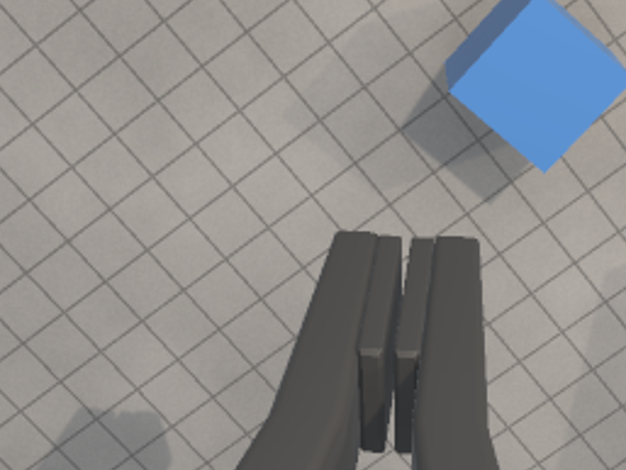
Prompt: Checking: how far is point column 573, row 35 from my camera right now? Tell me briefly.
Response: 228 mm.

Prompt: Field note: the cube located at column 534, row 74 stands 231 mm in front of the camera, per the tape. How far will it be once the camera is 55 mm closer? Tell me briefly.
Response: Going by the figure you gave, it's 176 mm.

